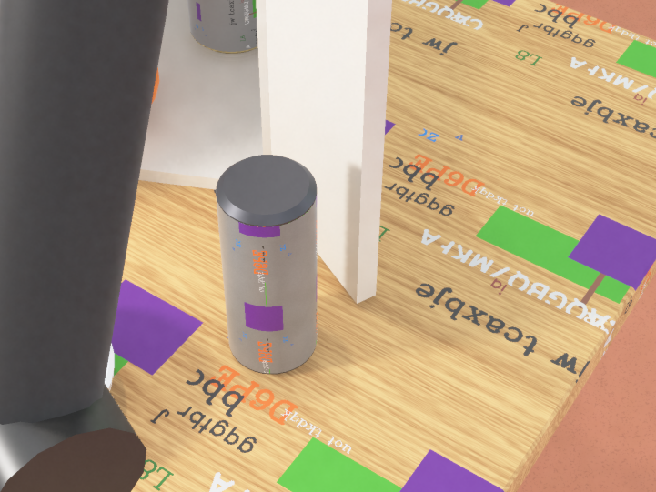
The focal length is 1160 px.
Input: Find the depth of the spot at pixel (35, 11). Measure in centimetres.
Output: about 31.9 centimetres
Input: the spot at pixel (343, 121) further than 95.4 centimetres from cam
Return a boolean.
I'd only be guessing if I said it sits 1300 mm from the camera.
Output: false
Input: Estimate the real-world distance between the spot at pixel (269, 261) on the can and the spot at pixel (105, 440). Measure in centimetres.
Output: about 20.1 centimetres
